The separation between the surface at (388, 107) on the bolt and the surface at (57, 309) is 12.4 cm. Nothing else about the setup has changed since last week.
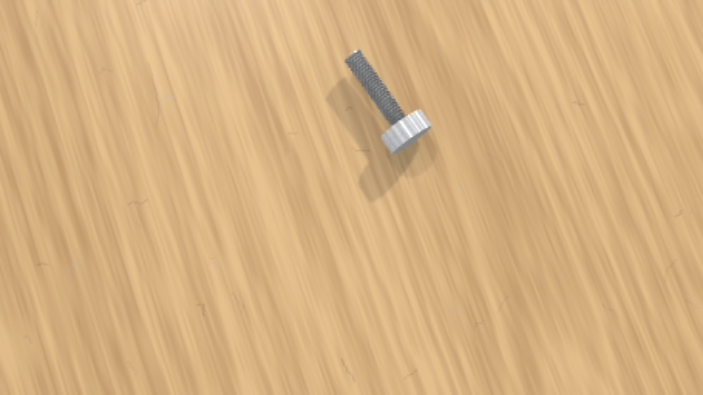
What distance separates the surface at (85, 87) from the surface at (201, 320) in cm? 8.7 cm
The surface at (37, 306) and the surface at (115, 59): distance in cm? 8.4 cm
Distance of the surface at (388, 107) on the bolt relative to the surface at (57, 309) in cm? 12.4 cm
